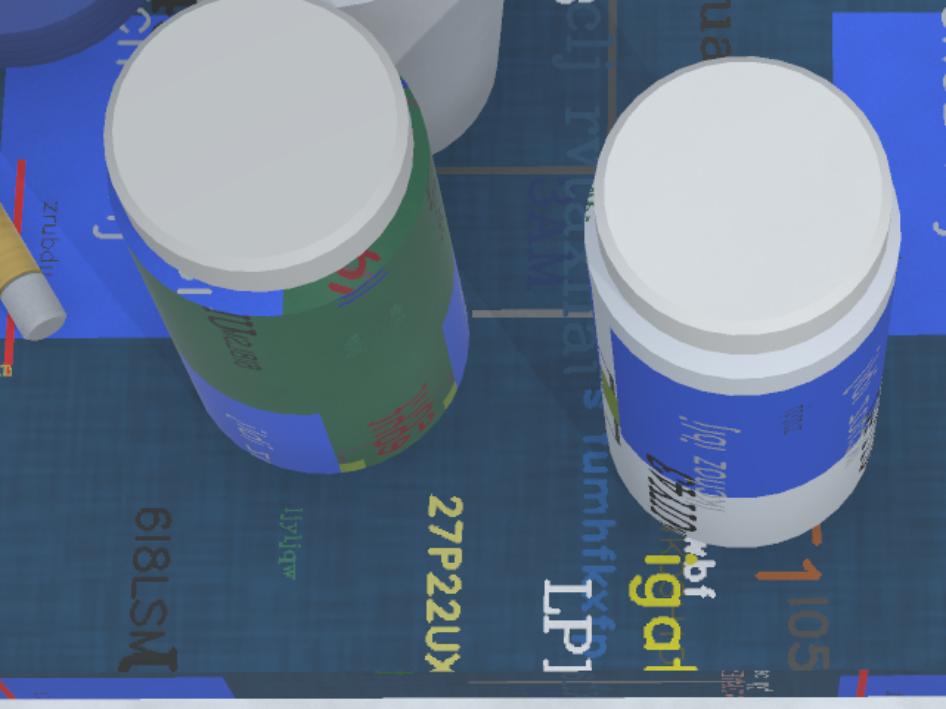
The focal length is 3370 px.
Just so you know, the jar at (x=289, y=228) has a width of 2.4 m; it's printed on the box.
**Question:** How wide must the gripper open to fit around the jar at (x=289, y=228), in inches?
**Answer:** Roughly 2.4 inches. The 2.4 m figure must have the wrong number or unit.

